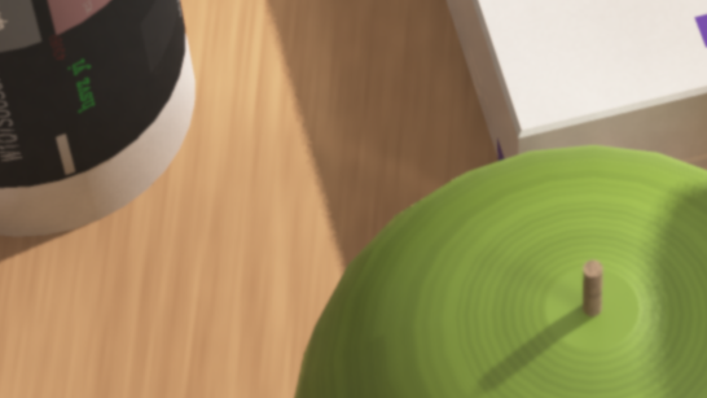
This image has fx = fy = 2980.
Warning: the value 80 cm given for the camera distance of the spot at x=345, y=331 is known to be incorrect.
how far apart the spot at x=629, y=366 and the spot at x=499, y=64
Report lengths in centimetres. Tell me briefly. Between the spot at x=629, y=366 and the spot at x=499, y=64, the distance is 9.6 cm.
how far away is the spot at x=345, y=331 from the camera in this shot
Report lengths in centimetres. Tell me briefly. The spot at x=345, y=331 has a depth from the camera of 40.2 cm.
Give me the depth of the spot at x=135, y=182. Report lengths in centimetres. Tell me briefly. The depth of the spot at x=135, y=182 is 48.7 cm.
